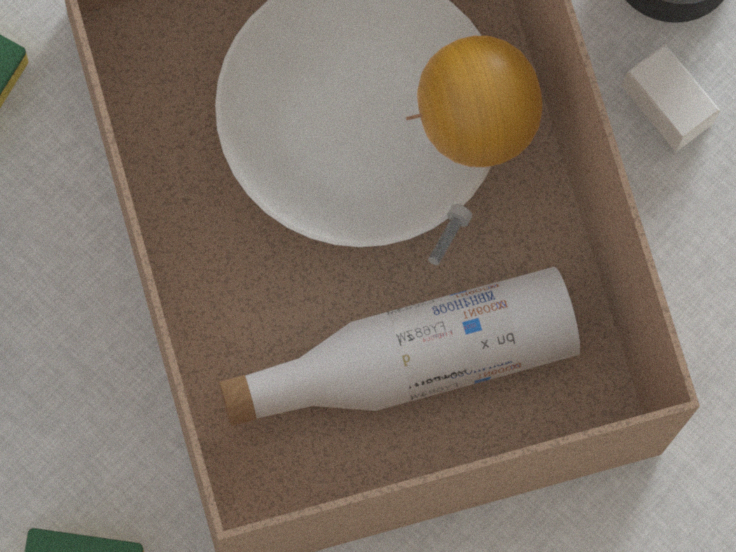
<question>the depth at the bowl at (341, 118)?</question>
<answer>190 cm</answer>
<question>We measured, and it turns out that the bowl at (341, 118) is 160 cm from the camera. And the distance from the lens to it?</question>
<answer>160 cm</answer>
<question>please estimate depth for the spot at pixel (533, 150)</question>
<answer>160 cm</answer>
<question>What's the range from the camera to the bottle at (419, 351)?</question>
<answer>152 cm</answer>
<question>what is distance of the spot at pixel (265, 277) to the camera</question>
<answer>158 cm</answer>
